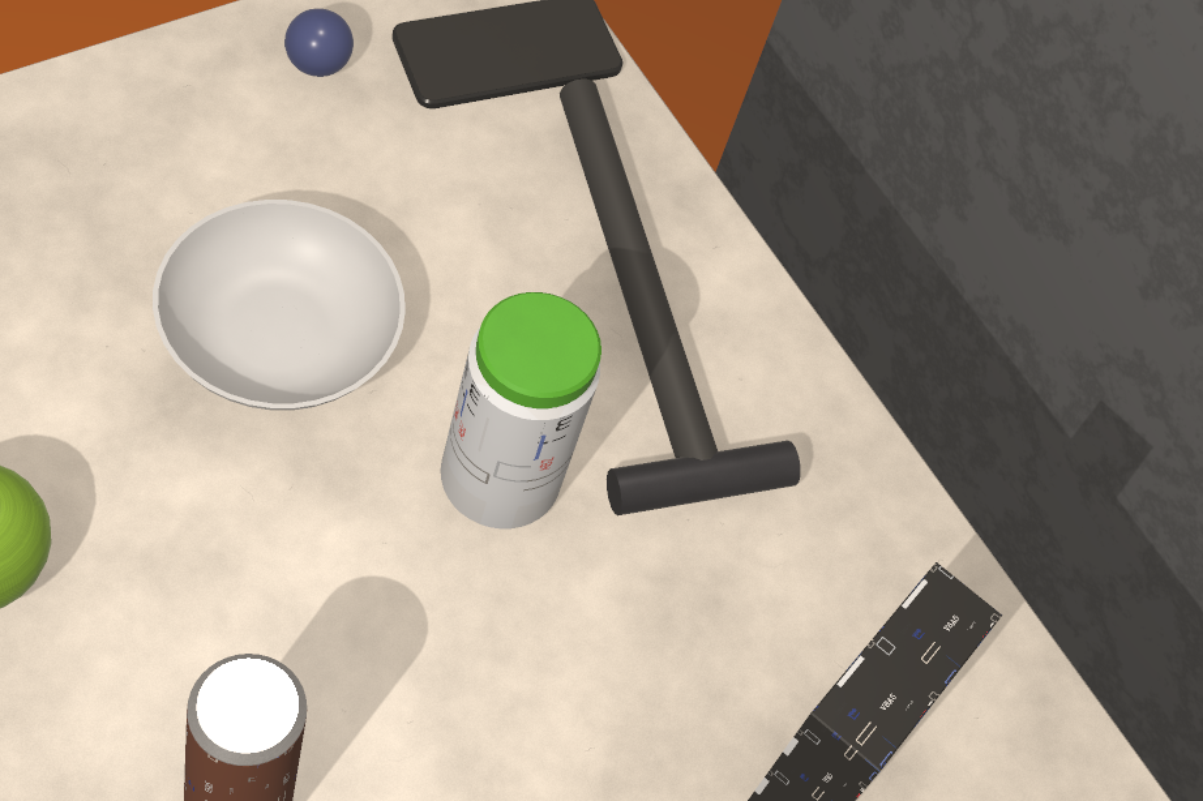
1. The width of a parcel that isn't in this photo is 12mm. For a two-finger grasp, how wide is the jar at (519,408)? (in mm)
About 66mm
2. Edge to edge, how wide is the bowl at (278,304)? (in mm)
About 140mm
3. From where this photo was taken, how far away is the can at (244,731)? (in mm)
About 885mm
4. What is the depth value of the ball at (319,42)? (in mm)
About 1230mm
